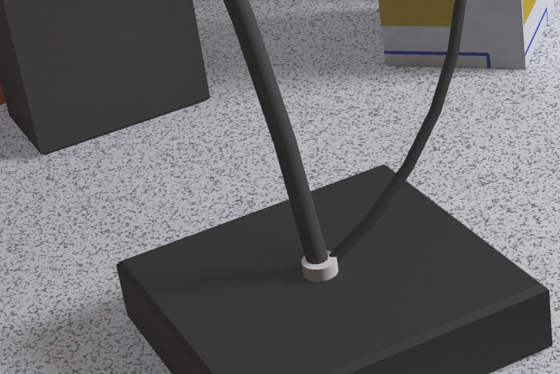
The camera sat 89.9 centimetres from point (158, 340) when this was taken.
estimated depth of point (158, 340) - 89.9 centimetres
